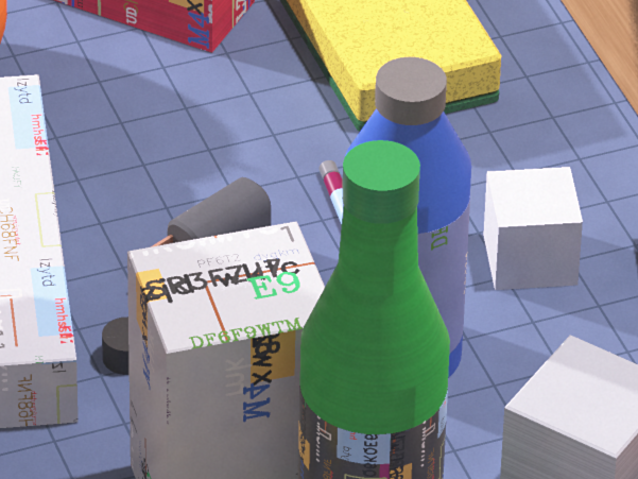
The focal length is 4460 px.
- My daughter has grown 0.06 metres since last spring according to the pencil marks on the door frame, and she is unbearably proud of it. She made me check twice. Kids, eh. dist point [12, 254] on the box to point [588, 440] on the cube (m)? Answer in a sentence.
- A straight line from point [12, 254] on the box to point [588, 440] on the cube would be 0.28 metres long.
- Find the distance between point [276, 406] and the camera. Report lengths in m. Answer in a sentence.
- The camera is separated from point [276, 406] by 1.84 metres.
